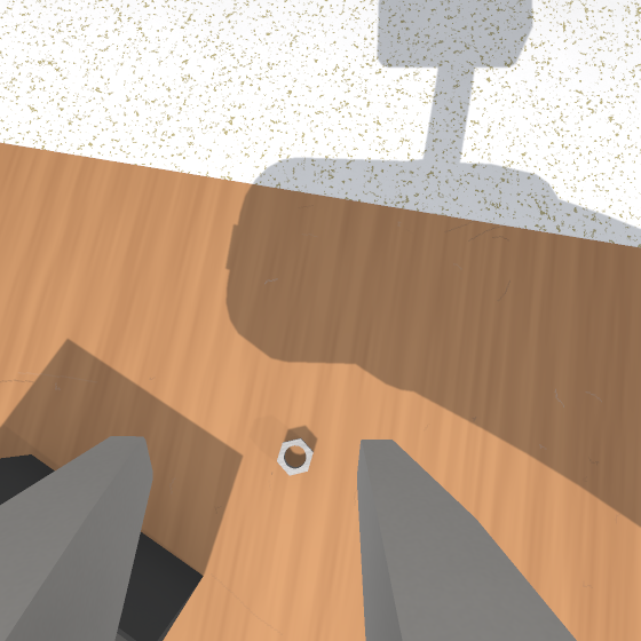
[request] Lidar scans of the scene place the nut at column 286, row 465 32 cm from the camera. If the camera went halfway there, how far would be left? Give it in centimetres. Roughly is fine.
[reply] 16
